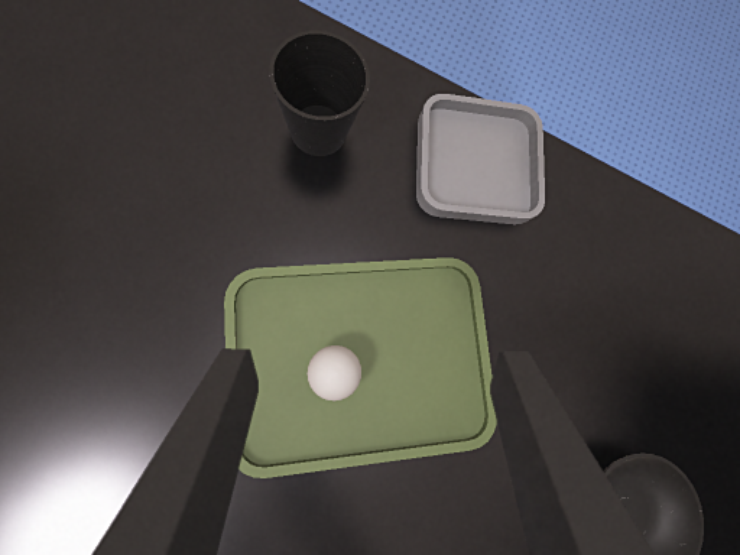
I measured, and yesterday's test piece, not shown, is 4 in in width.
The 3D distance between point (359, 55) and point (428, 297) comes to 8 in.
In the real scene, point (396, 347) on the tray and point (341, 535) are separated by 6 in, point to point.
